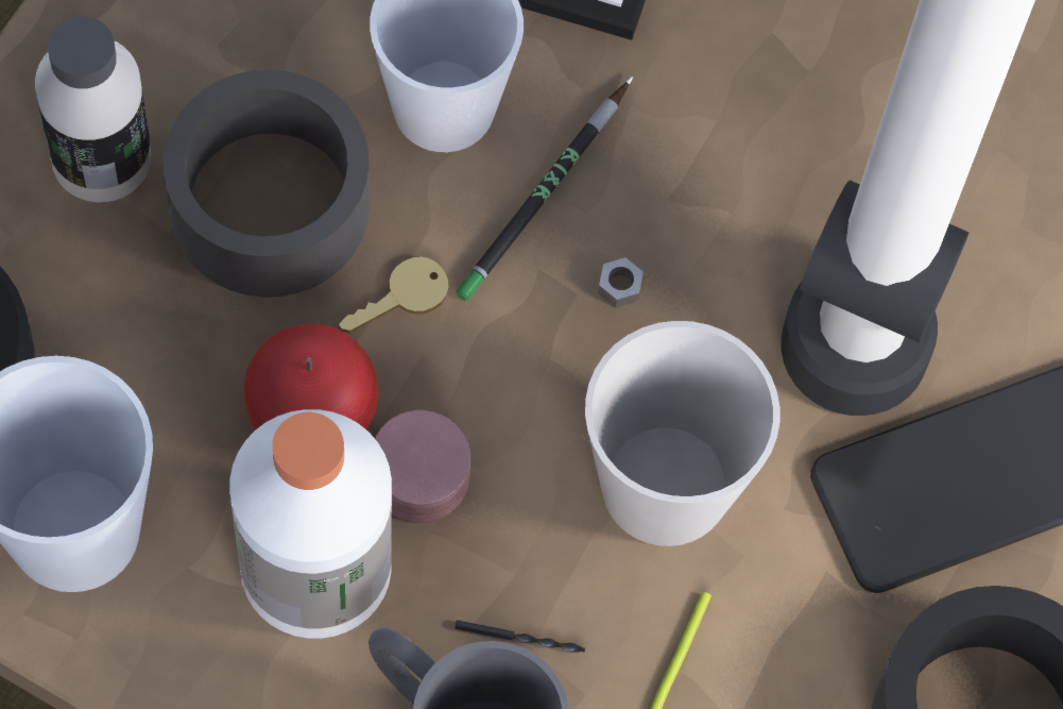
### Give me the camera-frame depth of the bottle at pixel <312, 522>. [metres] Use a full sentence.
The camera sees the bottle at pixel <312, 522> at a depth of 1.41 metres.

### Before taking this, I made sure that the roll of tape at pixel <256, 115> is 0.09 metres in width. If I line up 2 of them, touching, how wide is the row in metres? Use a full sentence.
That comes to 0.18 metres.

